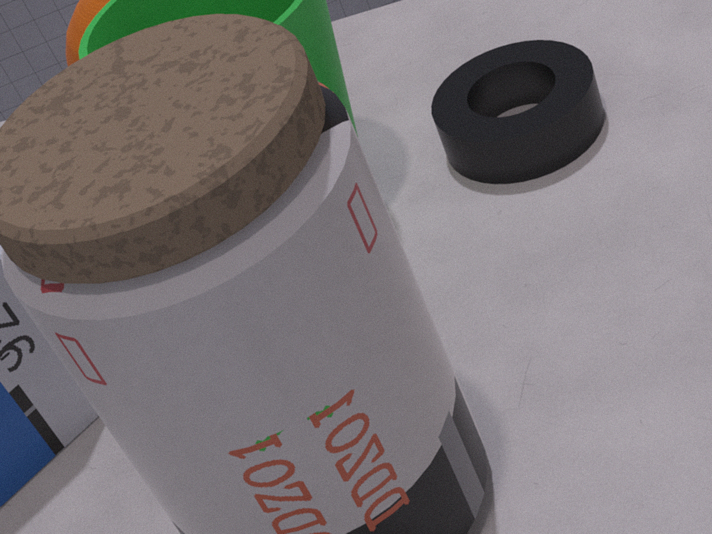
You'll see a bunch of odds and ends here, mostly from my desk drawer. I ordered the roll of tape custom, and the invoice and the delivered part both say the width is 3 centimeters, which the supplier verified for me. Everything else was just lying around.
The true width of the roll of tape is 3 centimeters.
